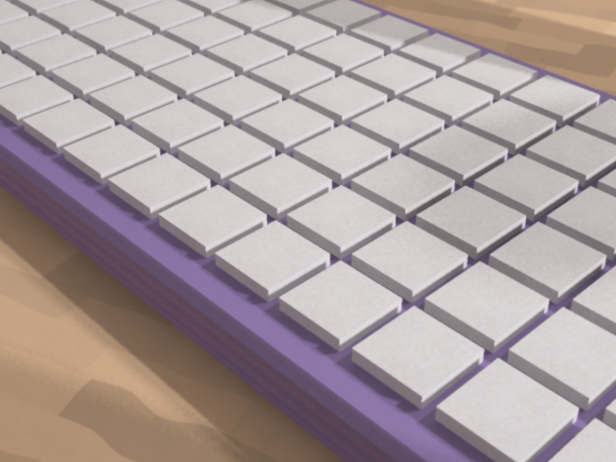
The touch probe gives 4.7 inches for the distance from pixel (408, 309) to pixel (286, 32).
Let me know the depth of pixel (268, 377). 6.4 inches.
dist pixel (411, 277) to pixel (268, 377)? 1.3 inches.
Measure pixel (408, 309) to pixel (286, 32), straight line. 4.7 inches.
